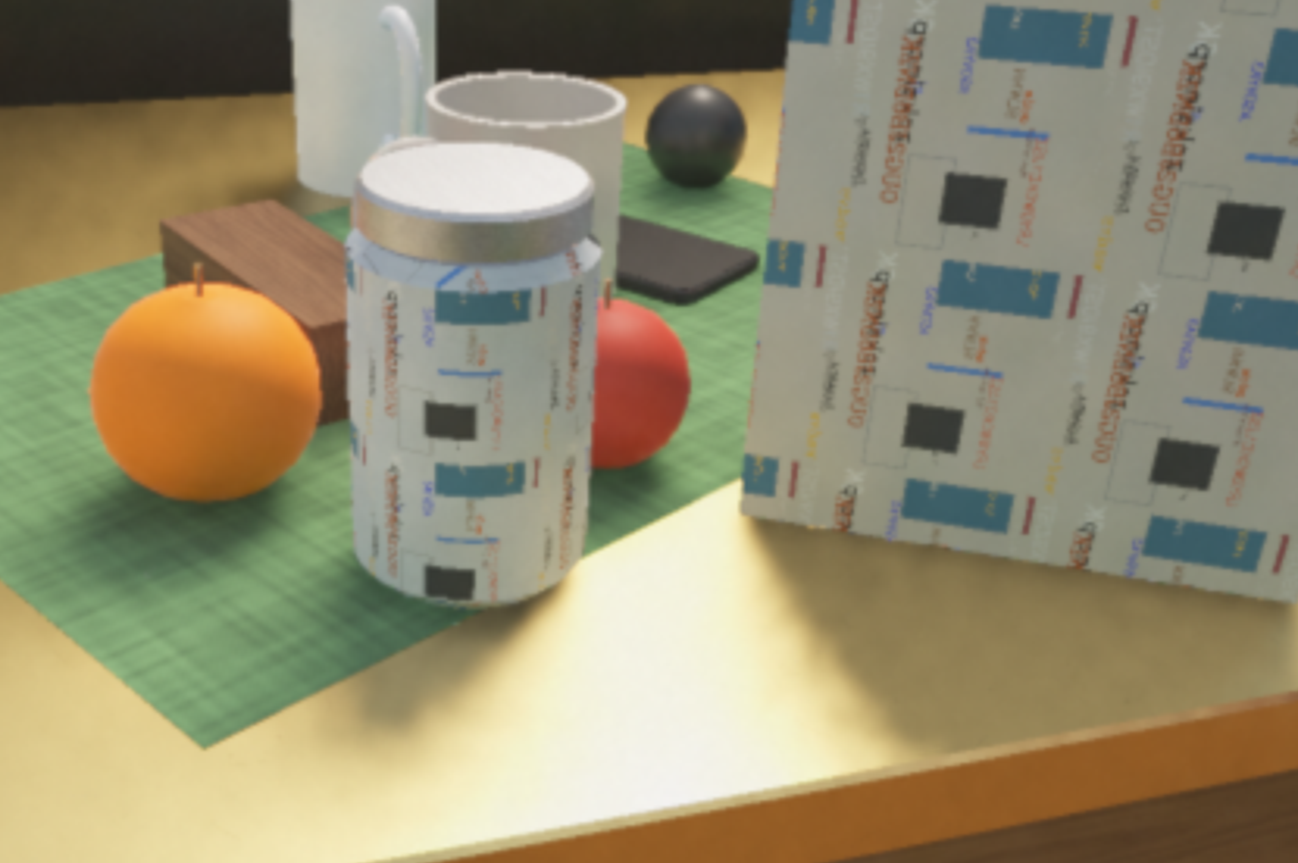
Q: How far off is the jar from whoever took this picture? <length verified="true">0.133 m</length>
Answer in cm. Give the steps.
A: Real size ≈ 13.3 cm, as given
Opposite edges: (472, 145), (472, 608)
Size in the image = 608 - 145 = 463 px
Focal length ≈ 1530 px
Depth = focal length * real size / size in the image = 1530 * 13.3 / 463 = 44.0 cm
